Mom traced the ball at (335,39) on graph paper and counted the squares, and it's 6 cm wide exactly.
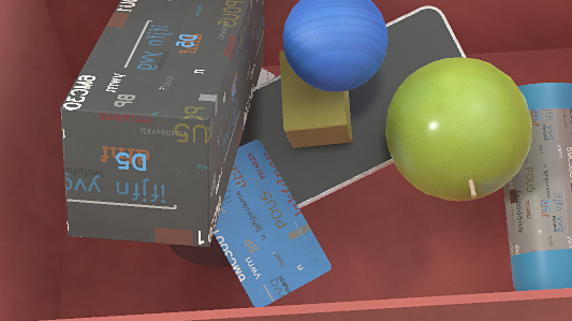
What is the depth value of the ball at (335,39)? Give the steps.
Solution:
Physical span = 6.0 cm (your figure)
Edge pixels: (298, 76), (372, 2)
Span in the image = √((372 − 298)² + (76 − 2)²) = 105 px
Focal length ≈ 1330 px
Depth = focal length × physical span / span in the image = 1330 × 6.0 / 105 = 76.0 cm
